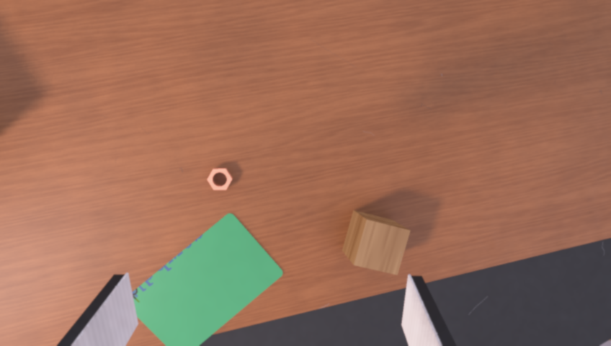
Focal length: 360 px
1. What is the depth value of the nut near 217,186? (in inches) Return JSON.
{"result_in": 8.5}
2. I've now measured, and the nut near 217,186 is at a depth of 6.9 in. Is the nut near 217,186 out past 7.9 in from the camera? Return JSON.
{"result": false}
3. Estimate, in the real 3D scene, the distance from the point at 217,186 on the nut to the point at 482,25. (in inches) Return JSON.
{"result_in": 6.4}
